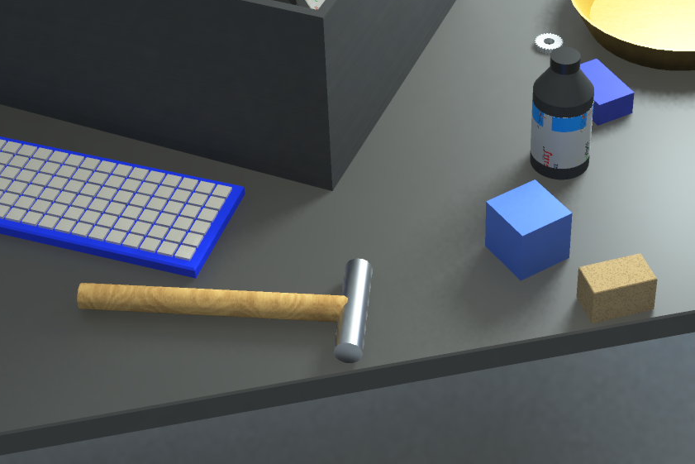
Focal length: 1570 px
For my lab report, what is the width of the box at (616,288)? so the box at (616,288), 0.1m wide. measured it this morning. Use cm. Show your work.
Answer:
True size ≈ 10.0 cm (as stated)
No estimate is needed, so the answer is 10.0 cm.
